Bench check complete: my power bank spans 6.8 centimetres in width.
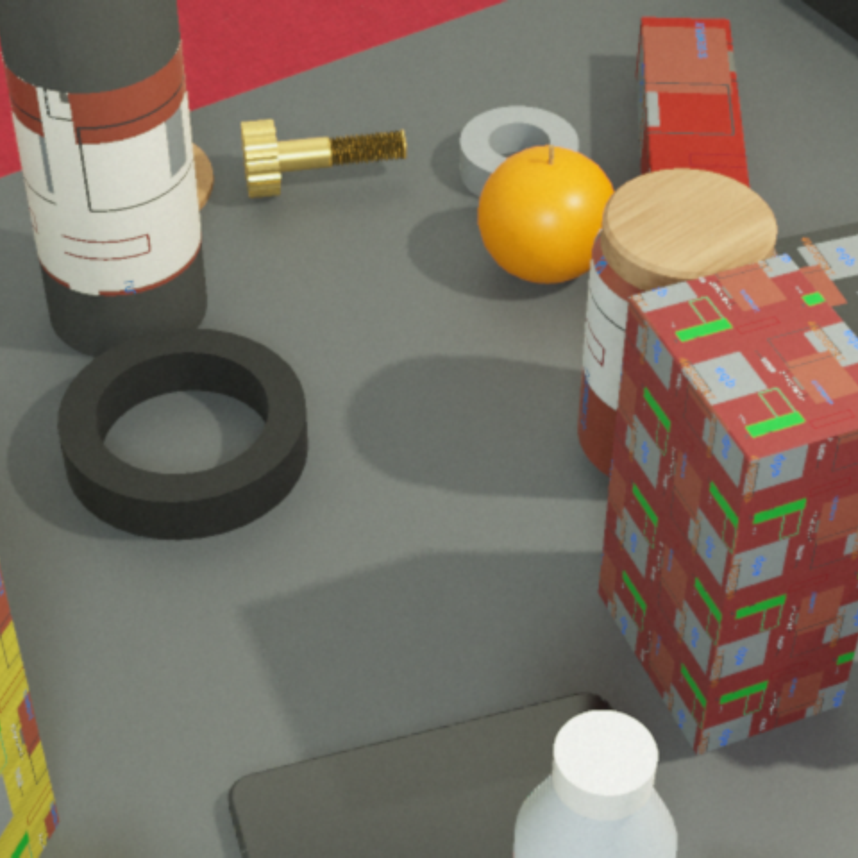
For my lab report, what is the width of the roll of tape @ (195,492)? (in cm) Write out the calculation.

Distance ~ 82.7 cm
Edge pixels: (59, 434), (306, 434)
Size in the image = 306 - 59 = 247 px
Focal length ~ 1910 px
Real size = distance * size in the image / focal length = 82.7 * 247 / 1910 = 10.7 cm
